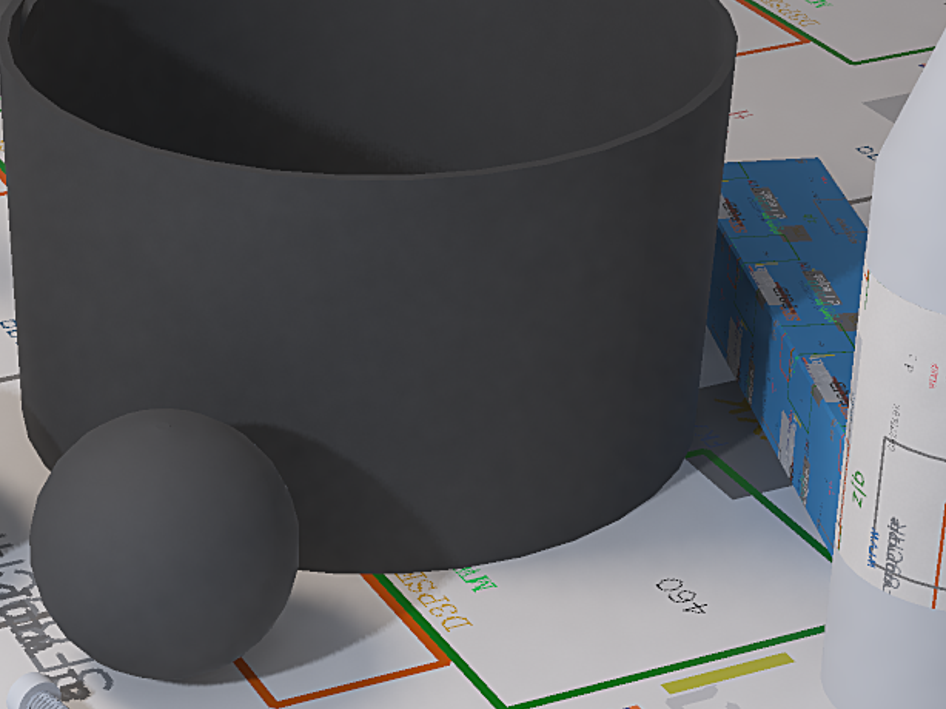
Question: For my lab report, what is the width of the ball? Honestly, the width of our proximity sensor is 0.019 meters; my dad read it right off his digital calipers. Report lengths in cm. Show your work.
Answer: Distance ~ 74.6 cm
Edge pixels: (30, 544), (298, 544)
Apparent size = 298 - 30 = 268 px
Focal length ~ 3080 px
Physical size = distance * apparent size / focal length = 74.6 * 268 / 3080 = 6.5 cm
